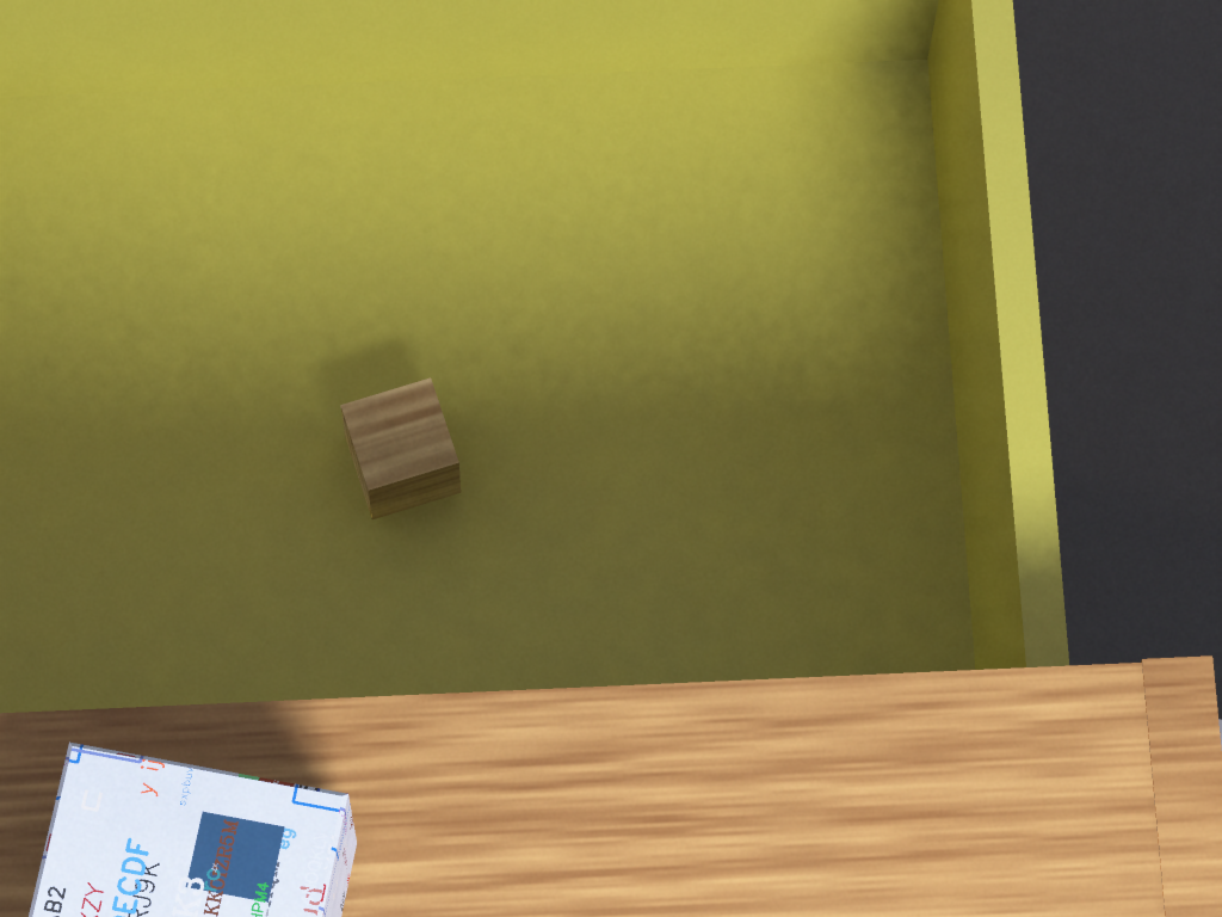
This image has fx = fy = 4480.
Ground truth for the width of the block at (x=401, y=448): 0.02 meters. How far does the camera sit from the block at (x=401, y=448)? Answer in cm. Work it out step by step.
Physical span ≈ 2.0 cm (given)
Edge pixels: (354, 463), (449, 434)
Span in the image = √((449 − 354)² + (463 − 434)²) = 99 px
Depth = focal length × physical span ÷ span in the image = 4480 × 2.0 ÷ 99 = 90.5 cm
